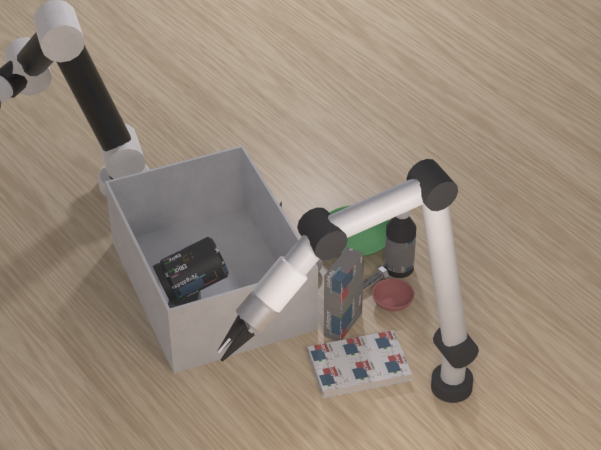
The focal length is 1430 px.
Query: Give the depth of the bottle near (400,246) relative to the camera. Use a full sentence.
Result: Measured from the camera, the bottle near (400,246) is 2.87 meters away.
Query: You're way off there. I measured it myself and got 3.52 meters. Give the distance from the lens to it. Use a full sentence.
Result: The bottle near (400,246) has a depth from the camera of 3.52 meters.
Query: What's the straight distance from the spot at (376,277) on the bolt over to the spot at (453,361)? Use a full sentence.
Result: The 3D distance between the spot at (376,277) on the bolt and the spot at (453,361) comes to 0.44 meters.
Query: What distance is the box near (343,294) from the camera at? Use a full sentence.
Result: The camera depth at the box near (343,294) is 3.33 meters.
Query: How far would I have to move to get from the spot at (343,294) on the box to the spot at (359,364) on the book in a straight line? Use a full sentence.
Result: In the real scene, the spot at (343,294) on the box and the spot at (359,364) on the book are separated by 0.17 meters, point to point.
